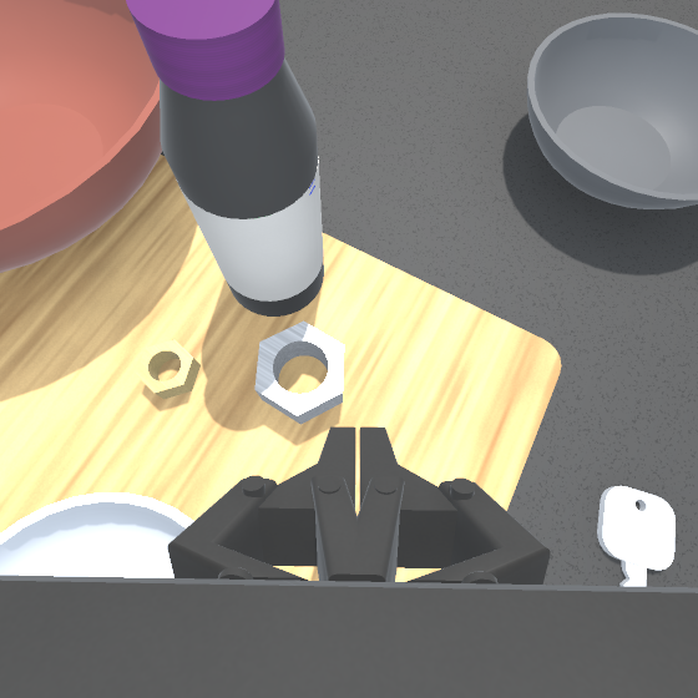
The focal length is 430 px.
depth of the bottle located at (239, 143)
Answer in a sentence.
It's about 10.2 centimetres away.
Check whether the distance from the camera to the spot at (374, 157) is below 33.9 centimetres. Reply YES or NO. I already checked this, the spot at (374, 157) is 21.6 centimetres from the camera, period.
YES
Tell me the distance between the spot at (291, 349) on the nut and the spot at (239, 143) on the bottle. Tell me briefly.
8.3 centimetres
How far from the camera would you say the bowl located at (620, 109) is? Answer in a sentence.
It's 22.7 centimetres away.
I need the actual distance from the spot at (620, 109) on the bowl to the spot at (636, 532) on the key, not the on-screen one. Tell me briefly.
Straight line: 20.9 centimetres.
